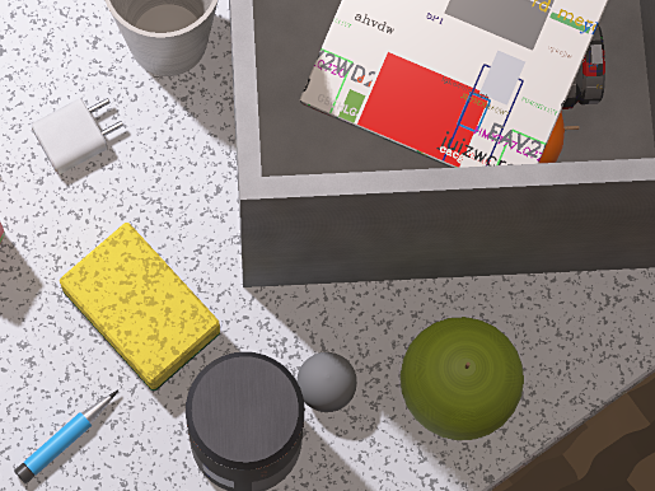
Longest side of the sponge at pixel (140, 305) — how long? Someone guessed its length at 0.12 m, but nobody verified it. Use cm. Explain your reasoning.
Depth ~ 150.0 cm
Endpoints: (91, 251), (189, 360)
Apparent size = sqrt((189 - 91)**2 + (360 - 251)**2) = 147 px
Focal length ~ 2270 px
Actual size = depth * apparent size / focal length = 150.0 * 147 / 2270 = 9.7 cm
